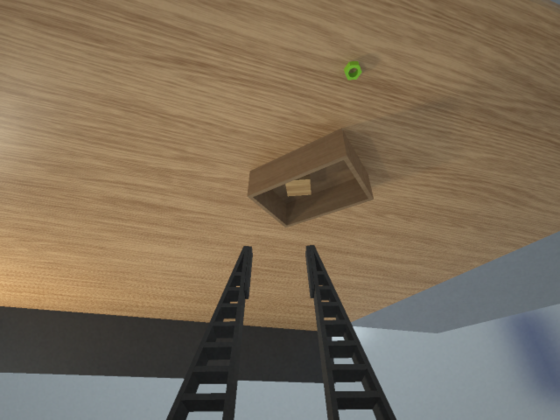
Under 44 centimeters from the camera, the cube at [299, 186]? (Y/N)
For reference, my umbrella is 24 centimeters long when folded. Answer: Y
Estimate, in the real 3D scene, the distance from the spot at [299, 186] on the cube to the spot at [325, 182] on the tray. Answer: Somewhere around 5 centimeters.
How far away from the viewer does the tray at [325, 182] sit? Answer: Roughly 36 centimeters.
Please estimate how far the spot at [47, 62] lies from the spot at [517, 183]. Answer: Estimated: 54 centimeters.
